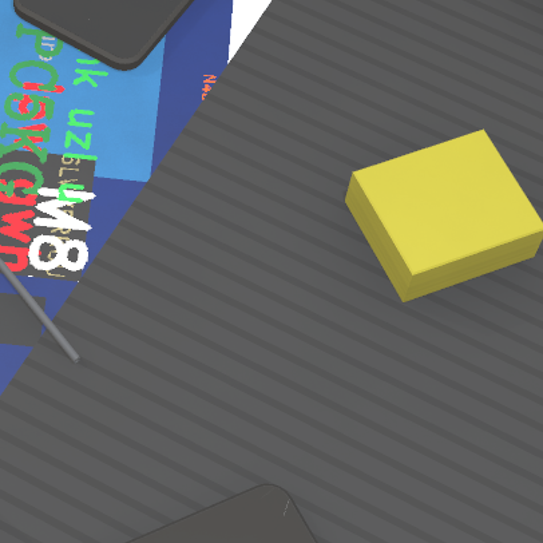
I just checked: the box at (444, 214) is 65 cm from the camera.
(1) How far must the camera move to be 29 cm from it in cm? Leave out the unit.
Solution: 36
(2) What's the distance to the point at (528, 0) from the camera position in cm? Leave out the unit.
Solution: 74
